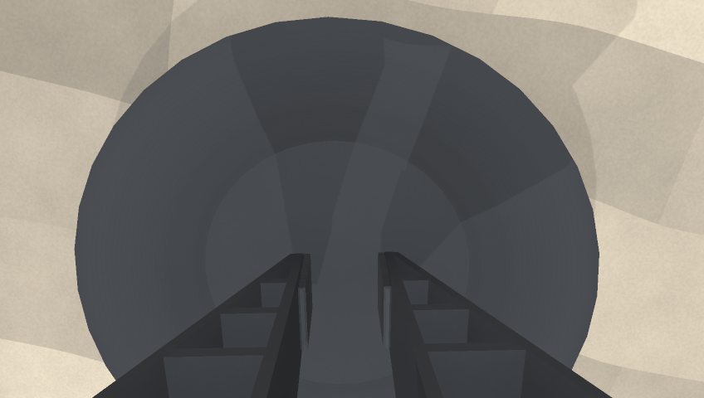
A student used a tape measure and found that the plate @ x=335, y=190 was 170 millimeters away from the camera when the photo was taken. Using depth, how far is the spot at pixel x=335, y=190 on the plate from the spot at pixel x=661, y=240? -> 117 millimeters
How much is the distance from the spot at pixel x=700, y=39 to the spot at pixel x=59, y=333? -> 252 millimeters
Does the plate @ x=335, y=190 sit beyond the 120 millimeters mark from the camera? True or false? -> True
